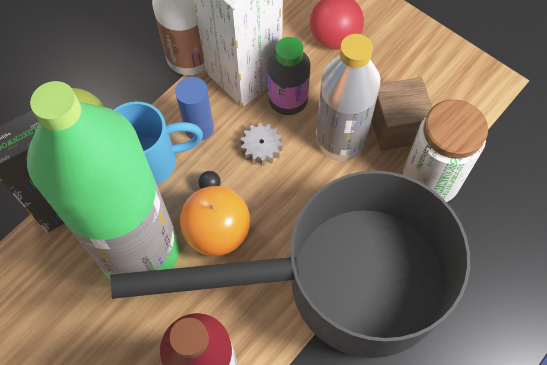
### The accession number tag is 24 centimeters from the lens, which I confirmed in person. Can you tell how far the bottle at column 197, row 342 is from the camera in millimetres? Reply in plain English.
About 532 mm.

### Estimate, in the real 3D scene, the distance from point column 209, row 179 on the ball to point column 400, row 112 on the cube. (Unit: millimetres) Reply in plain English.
It's about 225 mm.

